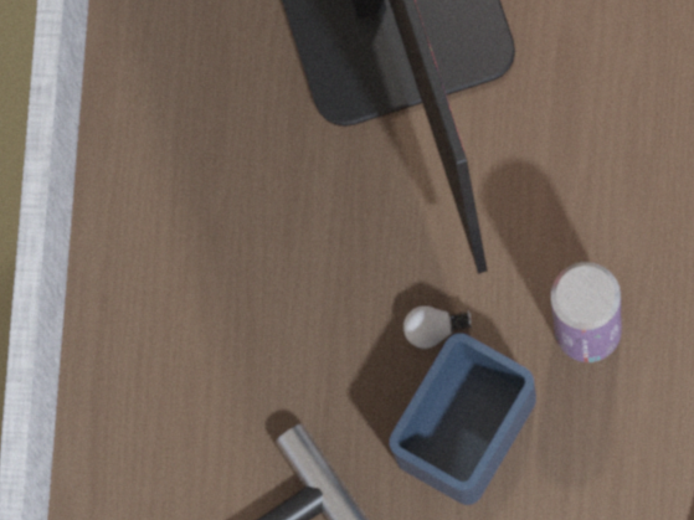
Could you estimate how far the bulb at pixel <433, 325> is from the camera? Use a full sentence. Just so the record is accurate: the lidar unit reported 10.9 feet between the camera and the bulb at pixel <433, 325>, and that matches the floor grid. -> The z-distance from the camera to the bulb at pixel <433, 325> is 10.9 feet.
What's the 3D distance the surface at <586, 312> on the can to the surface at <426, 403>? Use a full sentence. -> The segment joining the surface at <586, 312> on the can and the surface at <426, 403> has a length of 0.6 feet.
